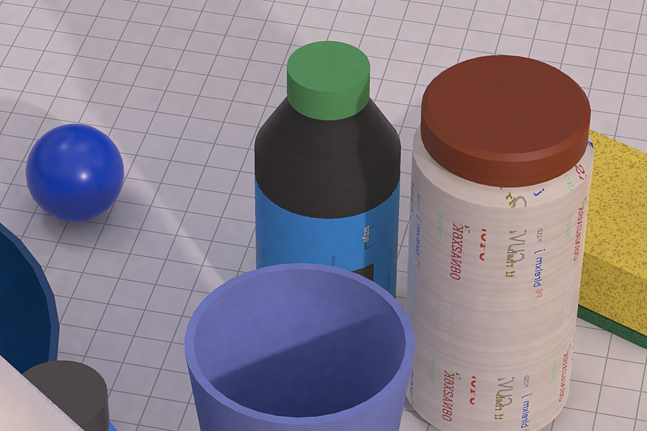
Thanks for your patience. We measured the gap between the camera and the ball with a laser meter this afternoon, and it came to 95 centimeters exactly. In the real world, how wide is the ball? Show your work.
Distance from the camera ≈ 95.0 cm (from the question)
Edges: (32, 147), (117, 197)
Apparent size = √((117 - 32)² + (197 - 147)²) = 99 px
Focal length ≈ 2350 px
True size = distance from the camera · apparent size / focal length = 95.0 · 99 / 2350 = 4.0 cm
